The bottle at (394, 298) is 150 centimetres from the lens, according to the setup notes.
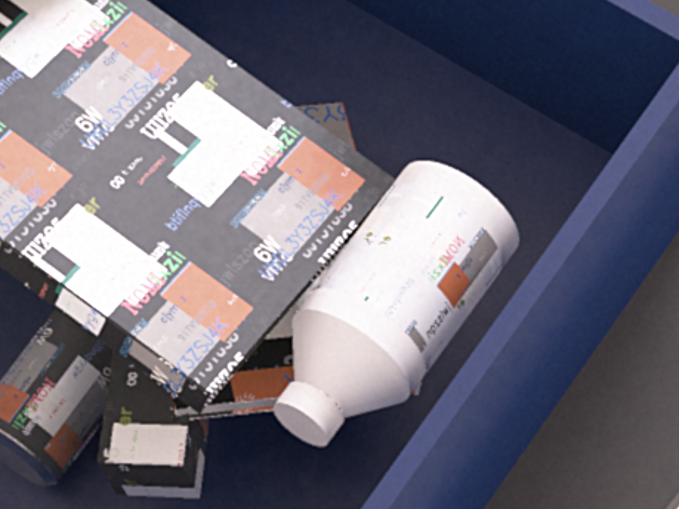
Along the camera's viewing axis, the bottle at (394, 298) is 150 centimetres out.
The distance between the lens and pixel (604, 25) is 157 centimetres.
